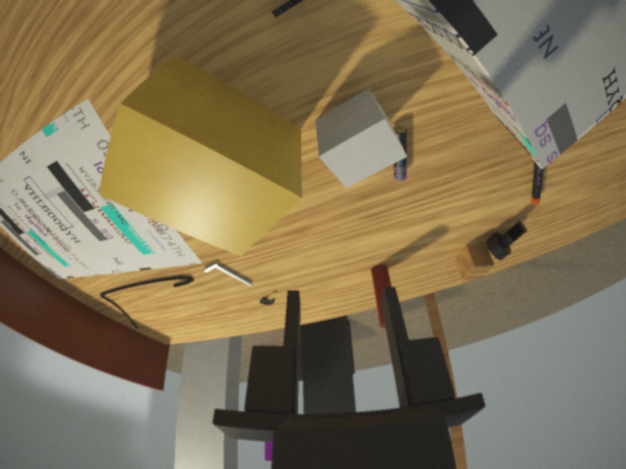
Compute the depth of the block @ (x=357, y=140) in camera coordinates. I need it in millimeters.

roughly 147 millimetres

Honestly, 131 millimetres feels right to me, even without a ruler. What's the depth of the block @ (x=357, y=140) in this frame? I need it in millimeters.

roughly 147 millimetres

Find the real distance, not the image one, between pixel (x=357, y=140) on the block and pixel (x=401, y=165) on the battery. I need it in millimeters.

roughly 67 millimetres

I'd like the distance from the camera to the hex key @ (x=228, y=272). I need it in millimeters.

roughly 314 millimetres

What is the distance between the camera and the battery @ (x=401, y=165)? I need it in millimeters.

roughly 200 millimetres

